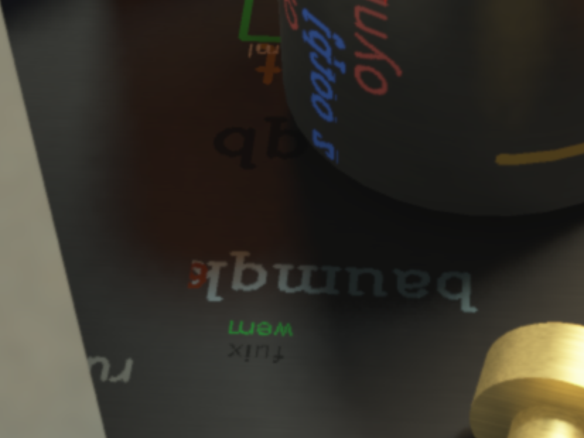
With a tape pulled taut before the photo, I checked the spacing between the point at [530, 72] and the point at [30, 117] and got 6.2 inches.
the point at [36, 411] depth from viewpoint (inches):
10.9
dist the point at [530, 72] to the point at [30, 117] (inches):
6.2
